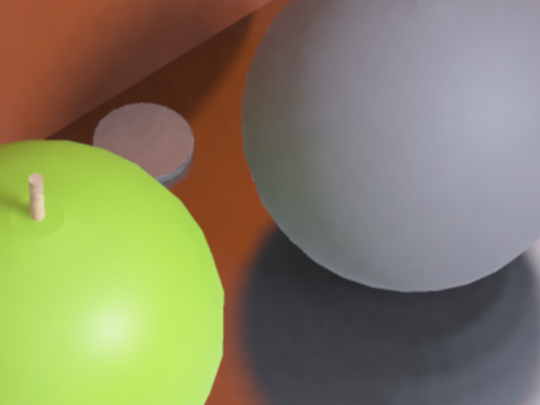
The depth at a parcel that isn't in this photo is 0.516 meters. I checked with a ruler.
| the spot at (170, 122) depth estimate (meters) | 0.59 |
